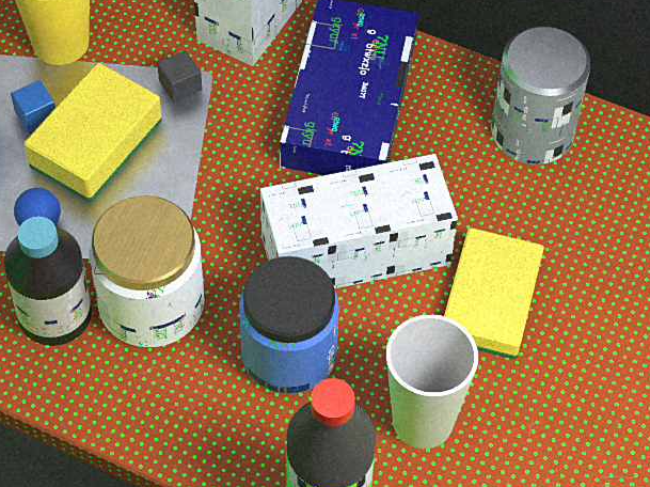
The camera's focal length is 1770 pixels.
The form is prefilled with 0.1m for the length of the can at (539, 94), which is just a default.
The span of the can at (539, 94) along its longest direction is 0.12m.
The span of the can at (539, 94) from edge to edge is 0.07m.
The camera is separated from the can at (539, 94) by 1.48m.
